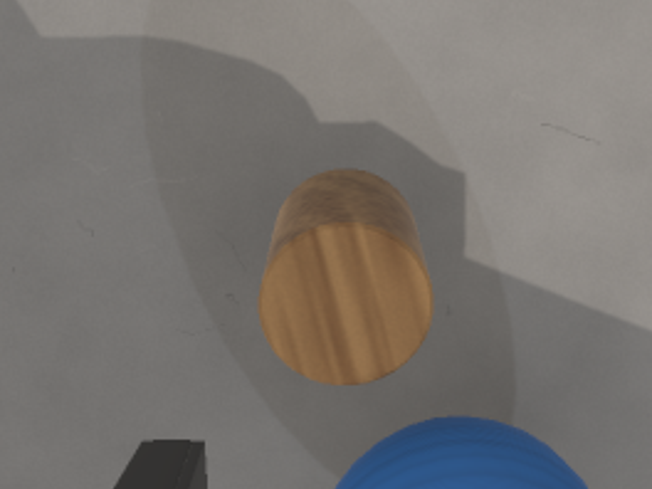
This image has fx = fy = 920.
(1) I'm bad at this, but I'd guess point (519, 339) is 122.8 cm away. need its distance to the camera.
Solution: Around 22.6 cm
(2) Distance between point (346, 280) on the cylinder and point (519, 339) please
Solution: Around 6.9 cm
